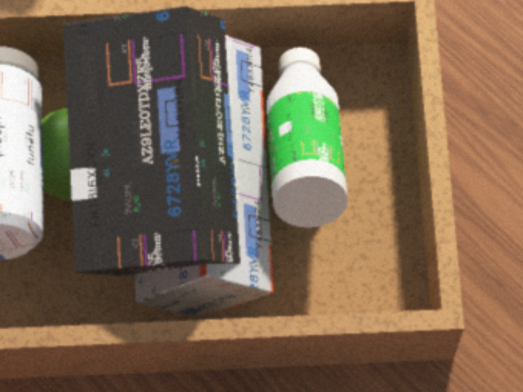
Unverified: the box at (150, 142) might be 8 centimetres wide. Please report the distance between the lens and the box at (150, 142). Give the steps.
True size ≈ 11.1 cm
Edge pixels: (69, 146), (231, 135)
Size in the image = √((231 − 69)² + (146 − 135)²) = 162 px
Focal length ≈ 2190 px
Distance from the camera = focal length × true size ÷ size in the image = 2190 × 11.1 ÷ 162 = 150.1 cm
